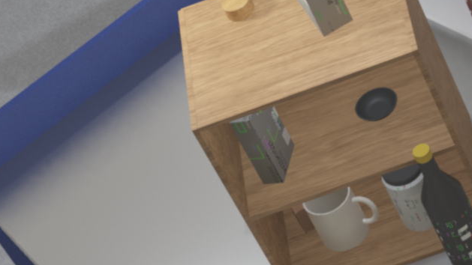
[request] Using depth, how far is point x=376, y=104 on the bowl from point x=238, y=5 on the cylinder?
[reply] About 0.31 metres apart.
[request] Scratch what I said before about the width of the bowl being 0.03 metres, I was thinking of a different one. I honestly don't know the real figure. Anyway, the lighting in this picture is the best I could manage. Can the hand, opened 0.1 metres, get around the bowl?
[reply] yep
